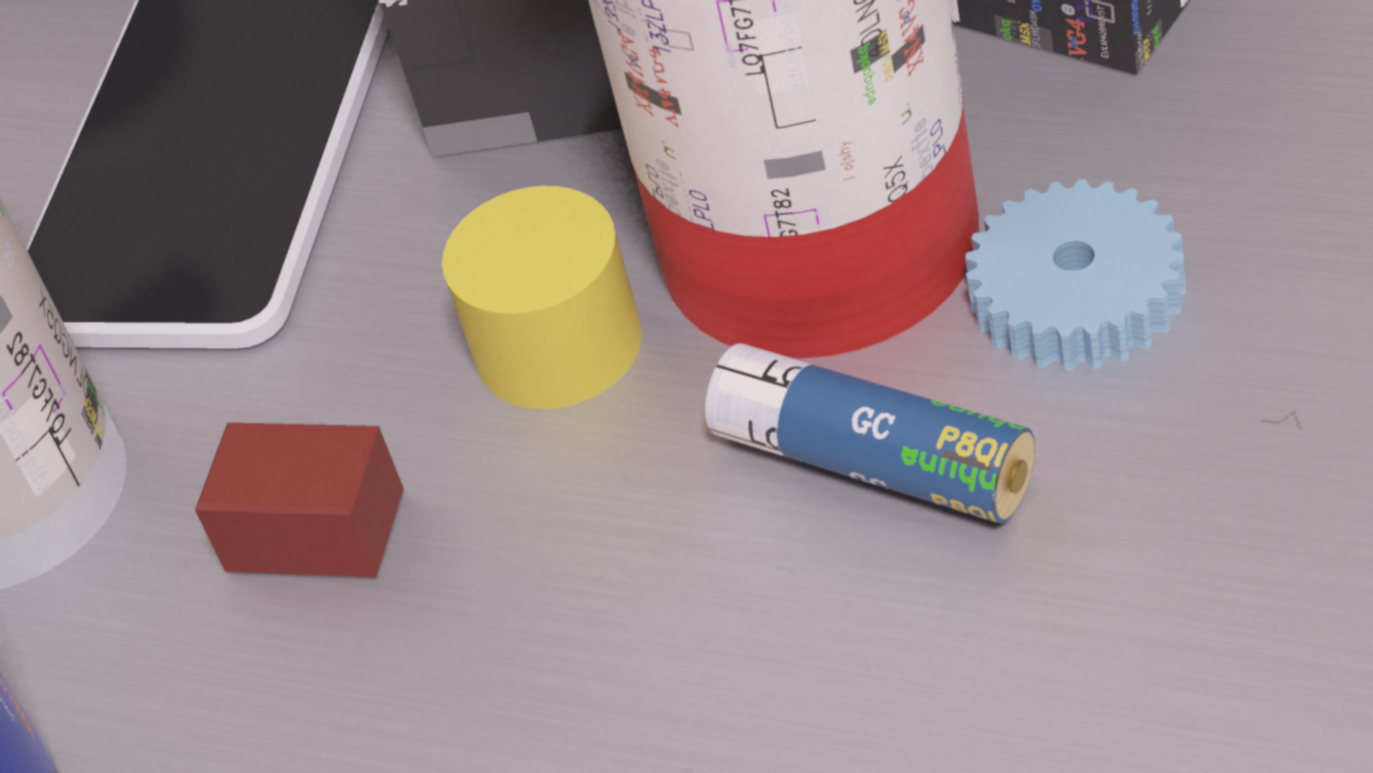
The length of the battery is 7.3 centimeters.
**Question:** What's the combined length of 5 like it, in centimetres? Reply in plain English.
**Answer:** Going by the figure you gave, it's 36.5 centimetres.

